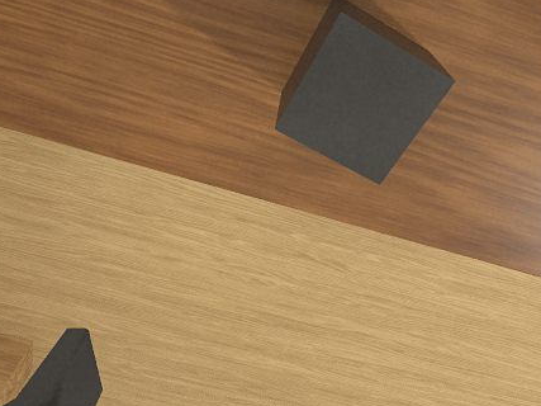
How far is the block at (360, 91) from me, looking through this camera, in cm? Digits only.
18.7

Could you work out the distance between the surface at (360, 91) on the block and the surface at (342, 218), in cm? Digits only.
9.9

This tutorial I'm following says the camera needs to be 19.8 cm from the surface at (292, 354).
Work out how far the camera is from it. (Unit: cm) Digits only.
144.3

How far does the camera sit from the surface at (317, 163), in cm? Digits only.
25.7

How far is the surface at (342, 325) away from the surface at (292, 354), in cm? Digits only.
18.6

